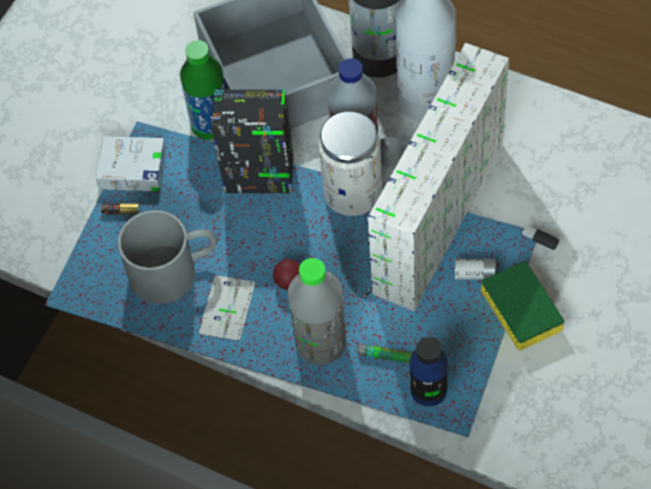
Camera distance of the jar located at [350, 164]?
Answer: approx. 2.08 m
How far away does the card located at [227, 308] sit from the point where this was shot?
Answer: approx. 2.13 m
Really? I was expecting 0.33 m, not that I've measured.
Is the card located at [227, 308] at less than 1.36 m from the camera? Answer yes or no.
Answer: no
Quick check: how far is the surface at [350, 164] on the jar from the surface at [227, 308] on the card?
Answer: approx. 0.24 m
